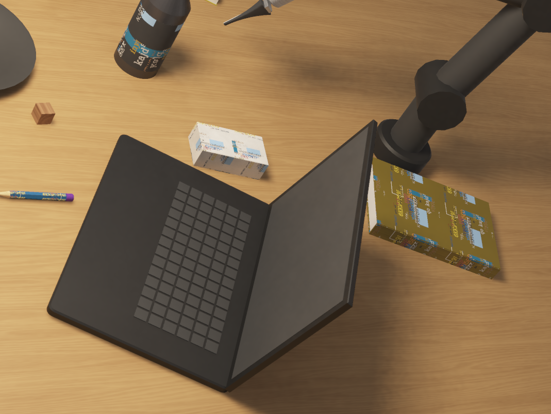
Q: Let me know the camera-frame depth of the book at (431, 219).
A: 181 centimeters
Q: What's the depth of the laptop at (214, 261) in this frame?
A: 154 centimeters
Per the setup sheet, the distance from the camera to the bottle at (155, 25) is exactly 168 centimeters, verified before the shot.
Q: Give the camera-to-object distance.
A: 168 centimeters
